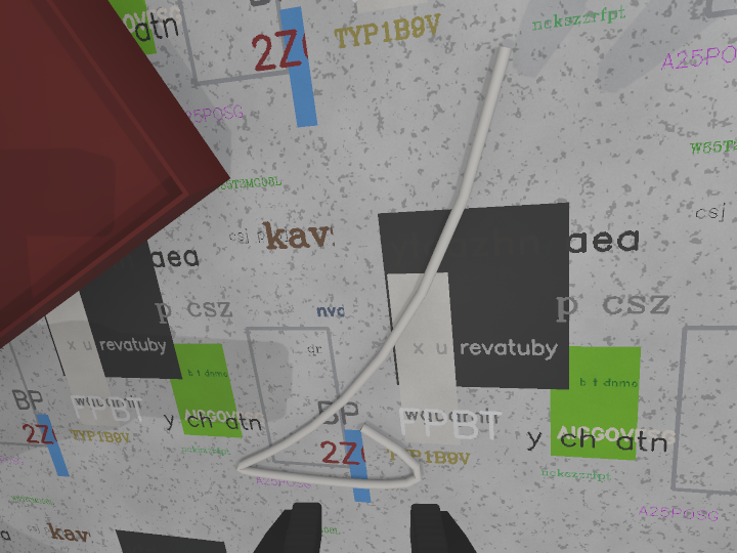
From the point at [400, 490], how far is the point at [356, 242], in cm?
14.6
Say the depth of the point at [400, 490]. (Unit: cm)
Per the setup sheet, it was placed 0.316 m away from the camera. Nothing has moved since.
31.6
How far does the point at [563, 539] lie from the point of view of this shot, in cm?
30.1
